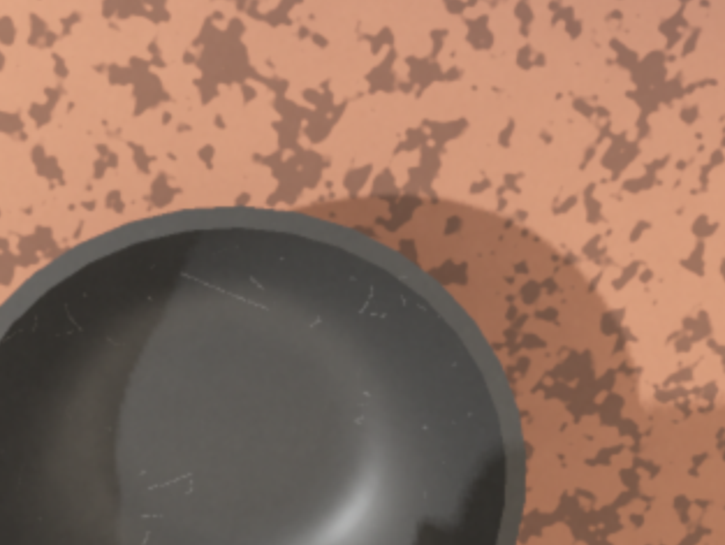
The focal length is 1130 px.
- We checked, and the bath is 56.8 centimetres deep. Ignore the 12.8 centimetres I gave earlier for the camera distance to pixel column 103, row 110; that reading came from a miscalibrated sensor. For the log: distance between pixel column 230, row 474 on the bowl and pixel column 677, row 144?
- The 3D distance between pixel column 230, row 474 on the bowl and pixel column 677, row 144 comes to 9 centimetres.
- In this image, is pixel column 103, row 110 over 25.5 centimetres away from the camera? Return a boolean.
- false
